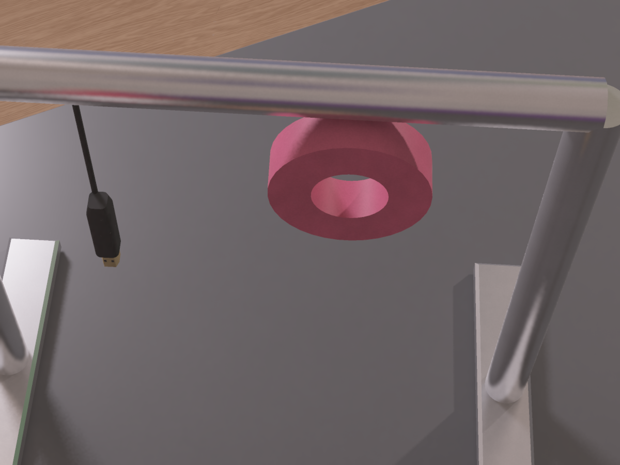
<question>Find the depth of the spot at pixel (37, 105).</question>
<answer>180.1 centimetres</answer>
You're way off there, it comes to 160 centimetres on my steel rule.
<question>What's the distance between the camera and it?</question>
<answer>160 centimetres</answer>
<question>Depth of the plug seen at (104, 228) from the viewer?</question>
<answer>50.1 centimetres</answer>
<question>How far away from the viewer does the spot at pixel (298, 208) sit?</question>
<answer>46.8 centimetres</answer>
